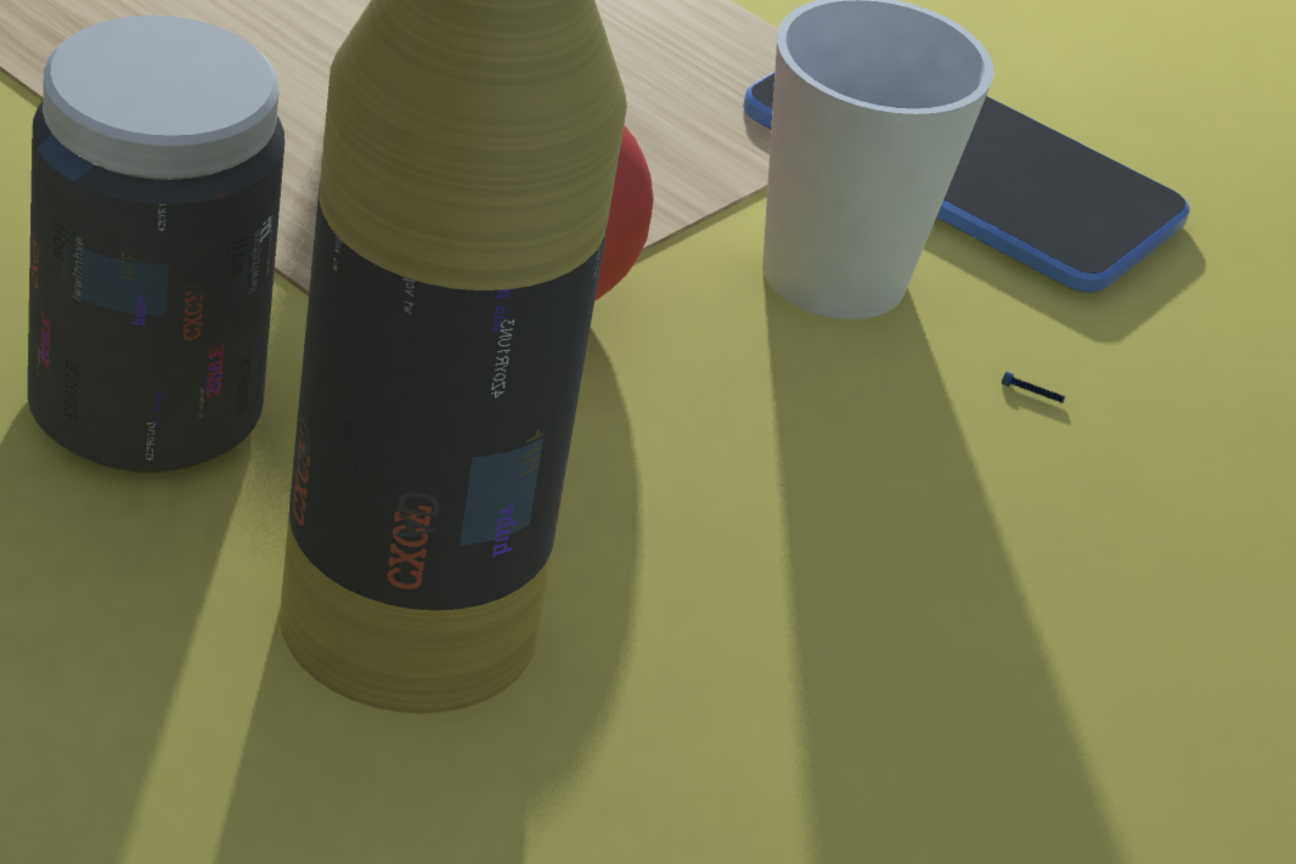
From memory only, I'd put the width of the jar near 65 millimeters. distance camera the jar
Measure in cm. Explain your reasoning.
Actual size ≈ 7.1 cm
Edge pixels: (31, 241), (275, 246)
Size in the image = √((275 - 31)² + (246 - 241)²) = 244 px
Focal length ≈ 2900 px
Depth = focal length · actual size / size in the image = 2900 · 7.1 / 244 = 84.4 cm
